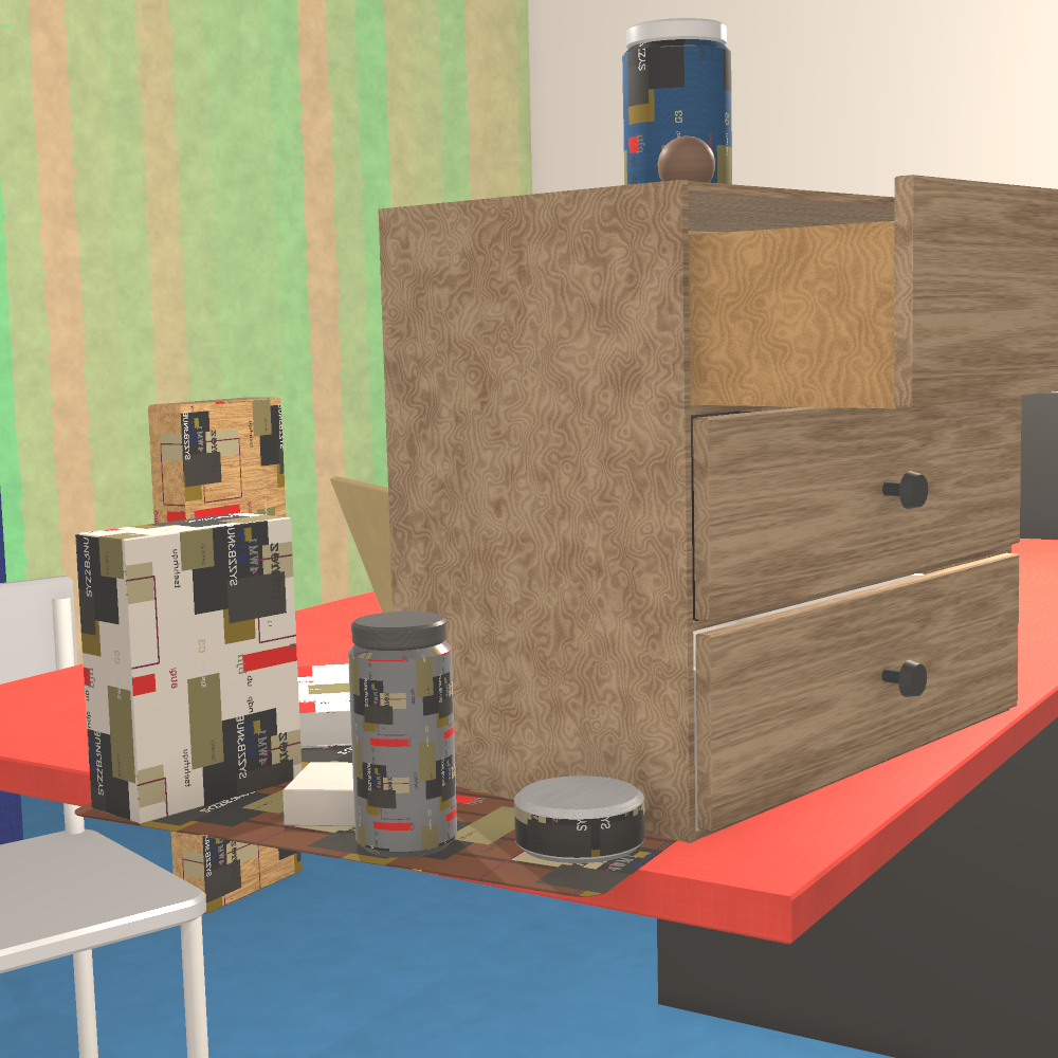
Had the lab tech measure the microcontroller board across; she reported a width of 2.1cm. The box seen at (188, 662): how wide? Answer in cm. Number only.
15.7
